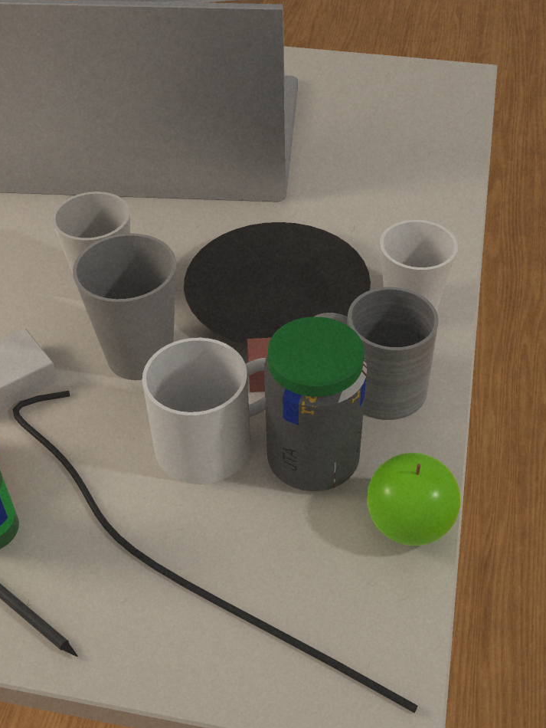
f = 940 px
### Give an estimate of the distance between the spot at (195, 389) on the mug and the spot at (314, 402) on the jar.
0.152m

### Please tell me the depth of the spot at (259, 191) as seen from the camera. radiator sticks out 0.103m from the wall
0.982m

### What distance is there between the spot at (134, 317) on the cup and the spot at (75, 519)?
0.165m

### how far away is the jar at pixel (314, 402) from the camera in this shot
0.659m

